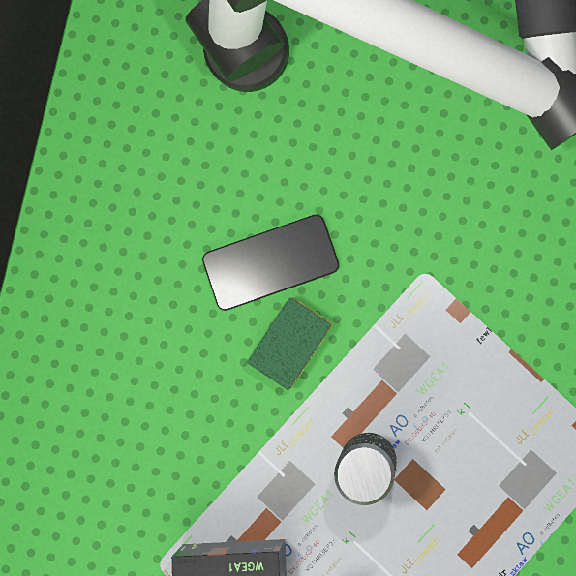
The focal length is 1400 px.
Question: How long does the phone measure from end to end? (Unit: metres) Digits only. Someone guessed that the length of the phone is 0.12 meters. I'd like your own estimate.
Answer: 0.15

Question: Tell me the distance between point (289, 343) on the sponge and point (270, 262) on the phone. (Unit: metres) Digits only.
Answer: 0.1

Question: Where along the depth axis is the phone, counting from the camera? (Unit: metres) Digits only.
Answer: 1.66

